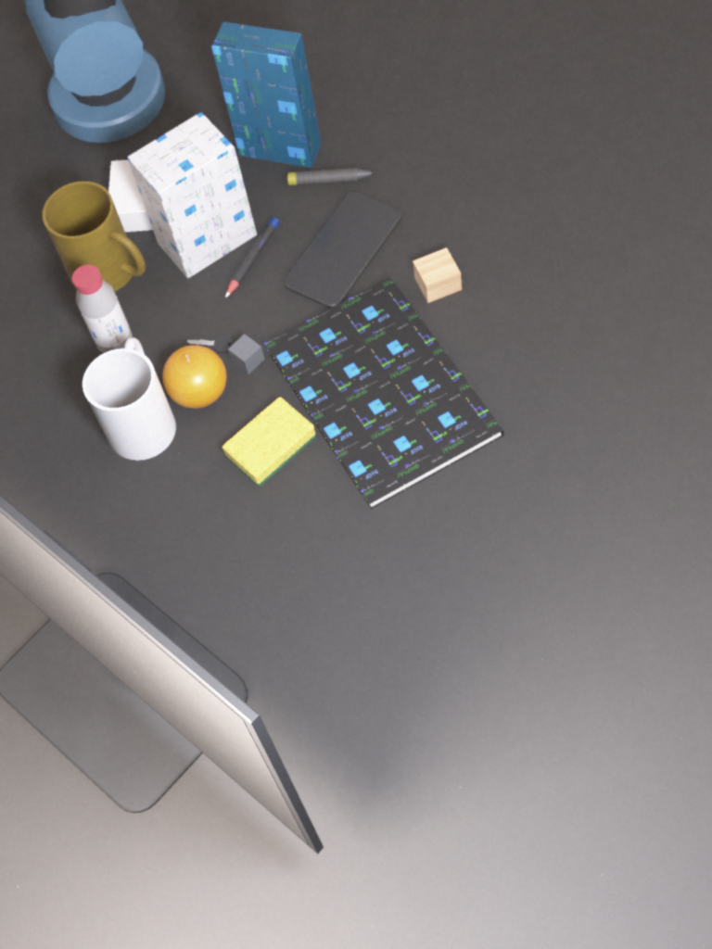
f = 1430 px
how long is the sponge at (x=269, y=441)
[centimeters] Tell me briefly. Around 8.8 cm long.
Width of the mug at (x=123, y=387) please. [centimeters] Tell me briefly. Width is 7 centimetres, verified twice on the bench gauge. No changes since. 7 cm, as you mentioned.
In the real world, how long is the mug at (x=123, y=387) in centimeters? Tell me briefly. It's 11.9 cm long.
